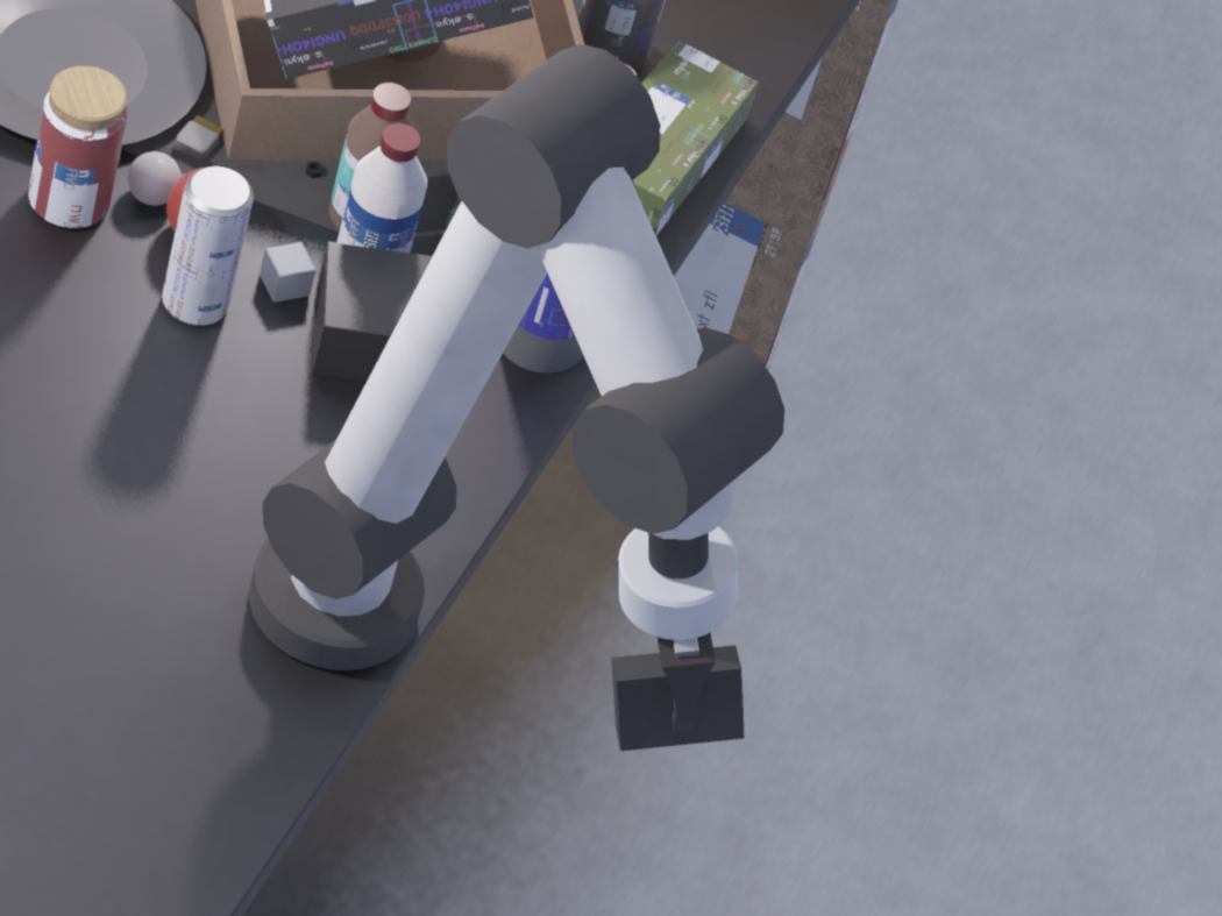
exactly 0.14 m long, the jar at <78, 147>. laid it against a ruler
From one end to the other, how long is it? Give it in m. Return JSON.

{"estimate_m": 0.14}

